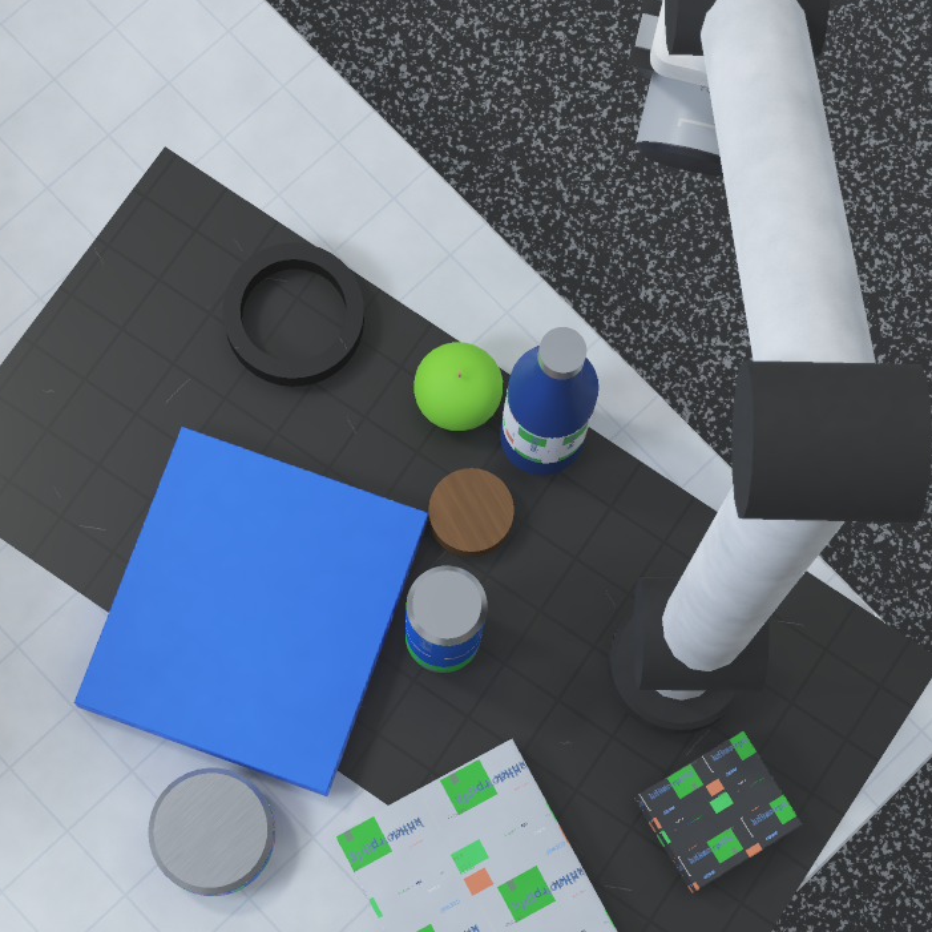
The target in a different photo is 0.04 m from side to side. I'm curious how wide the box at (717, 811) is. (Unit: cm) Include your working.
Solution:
Distance from the camera ~ 172.6 cm
Edges: (663, 845), (772, 777)
Span in pixels = sqrt((772 - 663)**2 + (845 - 777)**2) = 128 px
Focal length ~ 2530 px
True span = distance from the camera * span in pixels / focal length = 172.6 * 128 / 2530 = 8.7 cm
